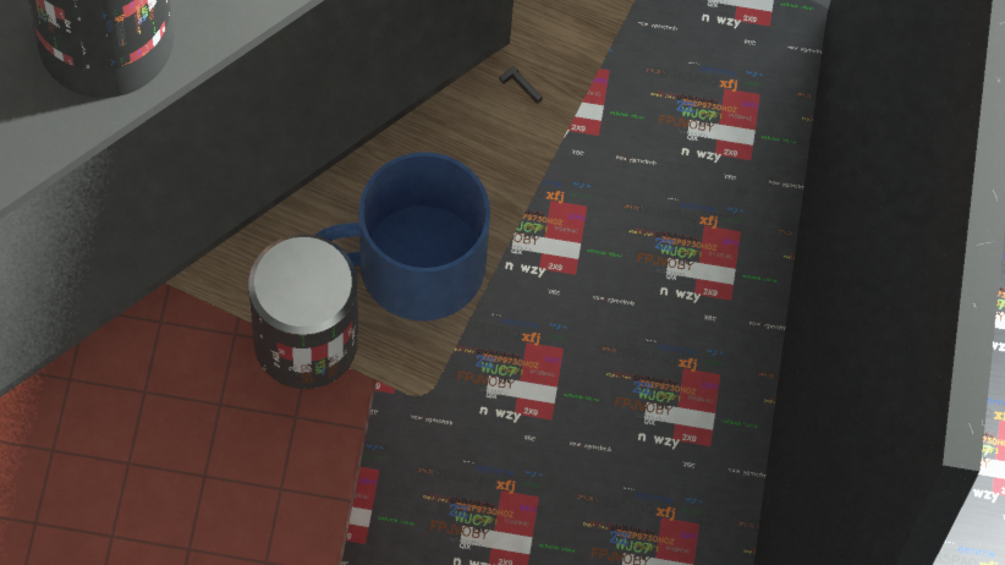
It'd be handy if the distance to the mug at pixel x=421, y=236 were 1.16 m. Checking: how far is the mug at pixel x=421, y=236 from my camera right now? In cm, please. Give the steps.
Physical size ≈ 11.1 cm
Opposite edges: (368, 290), (479, 180)
Size in the image = √((479 - 368)² + (290 - 180)²) = 156 px
Focal length ≈ 3190 px
Distance = focal length · physical size / size in the image = 3190 · 11.1 / 156 = 227.0 cm
